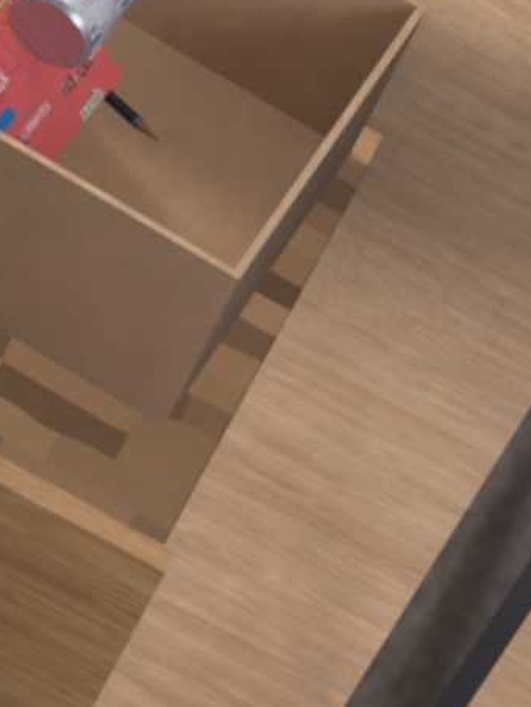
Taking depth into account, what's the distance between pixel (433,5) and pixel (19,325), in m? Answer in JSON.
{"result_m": 1.83}

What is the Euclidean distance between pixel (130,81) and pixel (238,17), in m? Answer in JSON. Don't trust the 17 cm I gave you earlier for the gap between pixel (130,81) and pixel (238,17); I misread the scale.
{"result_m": 0.1}

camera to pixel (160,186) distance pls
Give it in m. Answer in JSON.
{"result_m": 2.88}

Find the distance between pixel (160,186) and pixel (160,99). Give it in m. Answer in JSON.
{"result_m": 0.1}

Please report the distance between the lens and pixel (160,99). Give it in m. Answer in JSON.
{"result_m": 2.95}

